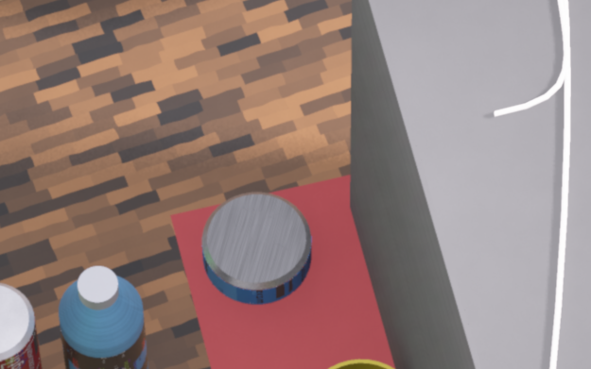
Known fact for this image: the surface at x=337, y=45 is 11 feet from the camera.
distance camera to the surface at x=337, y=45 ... 11 feet.
